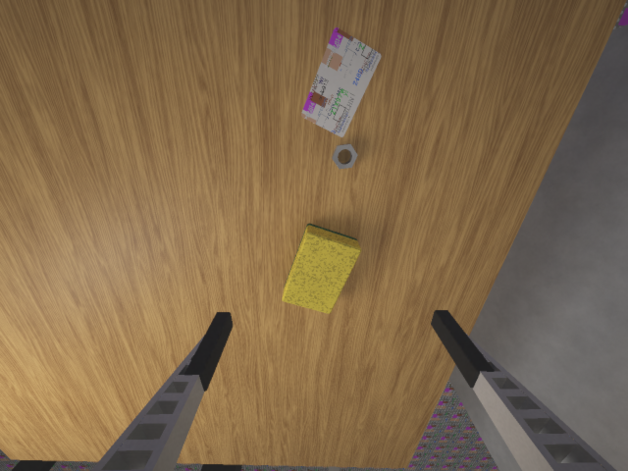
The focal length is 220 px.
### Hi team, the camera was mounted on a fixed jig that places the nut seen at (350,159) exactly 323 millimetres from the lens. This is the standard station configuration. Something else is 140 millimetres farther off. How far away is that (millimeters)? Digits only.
463

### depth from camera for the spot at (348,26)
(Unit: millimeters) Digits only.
272

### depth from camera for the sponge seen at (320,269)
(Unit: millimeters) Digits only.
364

